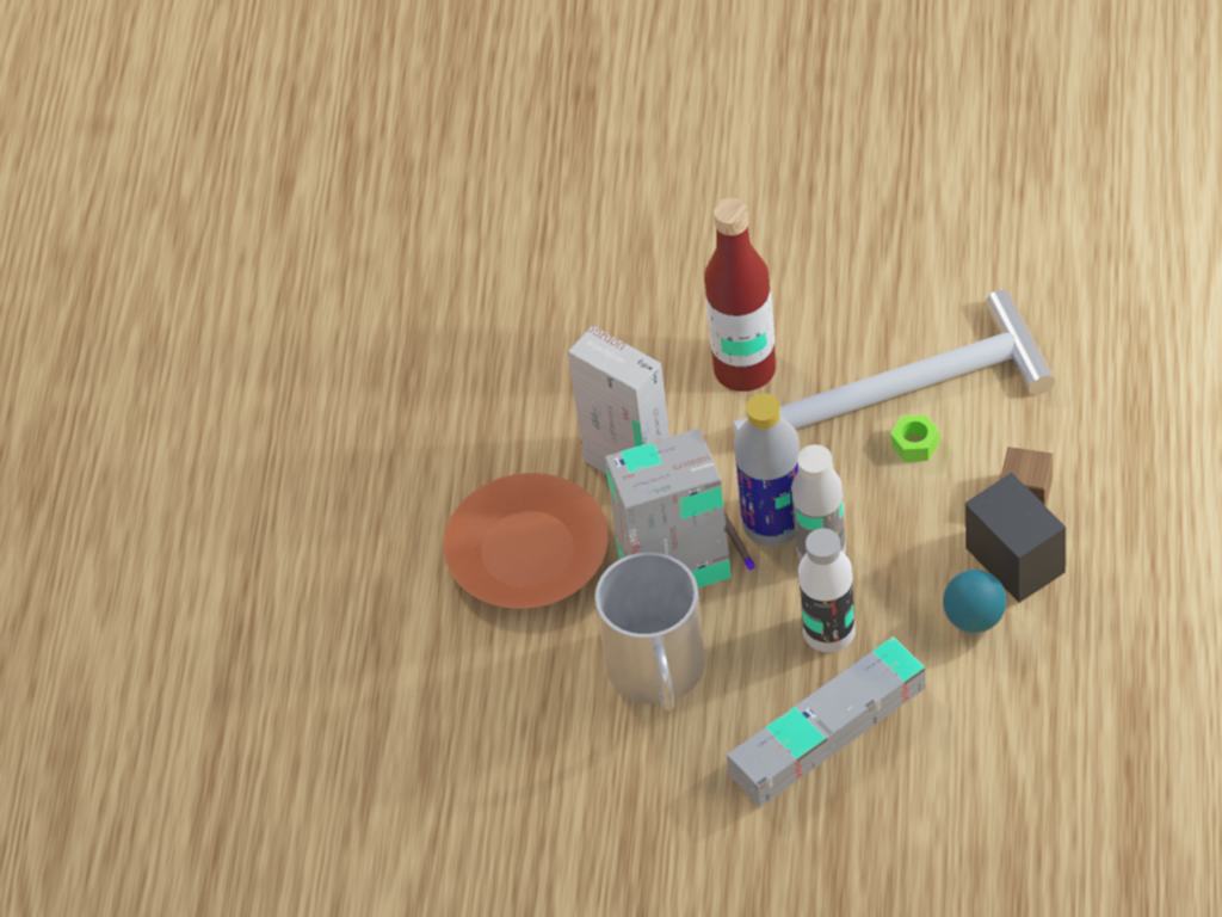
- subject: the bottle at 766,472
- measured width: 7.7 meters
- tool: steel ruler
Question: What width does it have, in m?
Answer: It looks closer to 0.05 meters, so I'd double-check that 7.7 meters.

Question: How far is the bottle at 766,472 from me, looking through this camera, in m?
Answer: 3.69 meters.

